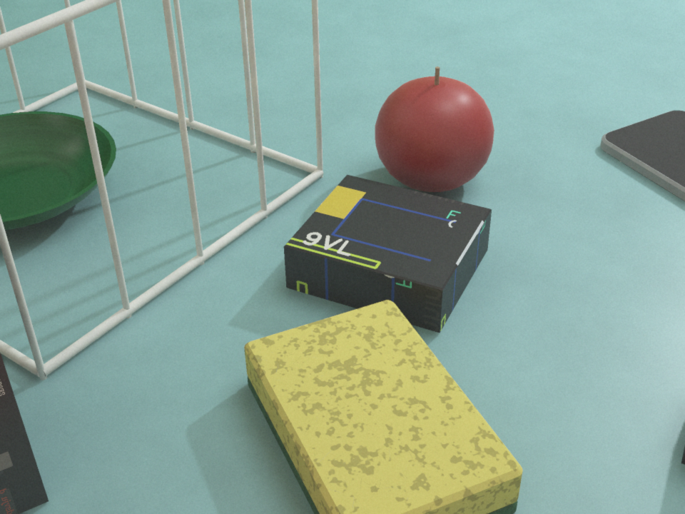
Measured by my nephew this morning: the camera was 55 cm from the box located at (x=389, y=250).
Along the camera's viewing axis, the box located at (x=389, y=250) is 55 cm out.
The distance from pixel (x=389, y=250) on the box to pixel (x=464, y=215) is 6.2 cm.
